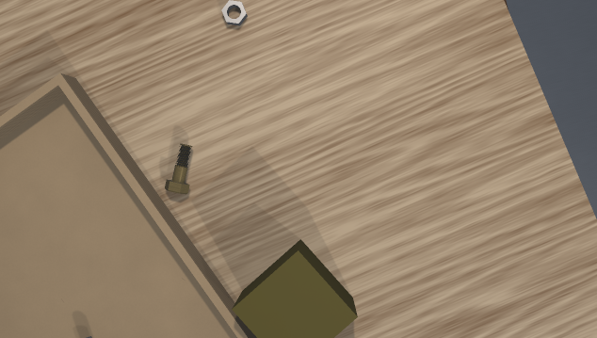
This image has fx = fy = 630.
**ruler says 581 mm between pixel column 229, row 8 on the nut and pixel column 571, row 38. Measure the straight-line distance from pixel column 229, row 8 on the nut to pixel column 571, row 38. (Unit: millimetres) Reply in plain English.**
Between pixel column 229, row 8 on the nut and pixel column 571, row 38, the distance is 581 mm.

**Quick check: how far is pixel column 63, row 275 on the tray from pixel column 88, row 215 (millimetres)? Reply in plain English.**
The segment joining pixel column 63, row 275 on the tray and pixel column 88, row 215 has a length of 29 mm.

